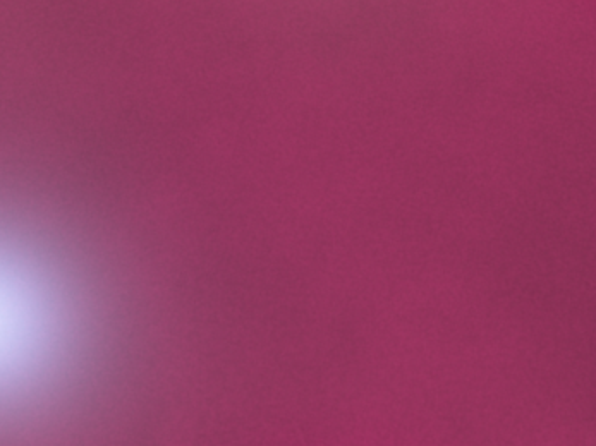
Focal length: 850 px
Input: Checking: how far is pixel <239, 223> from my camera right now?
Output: ~13.3 cm
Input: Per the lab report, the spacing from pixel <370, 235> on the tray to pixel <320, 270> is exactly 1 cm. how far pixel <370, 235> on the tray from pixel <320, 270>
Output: 1 cm
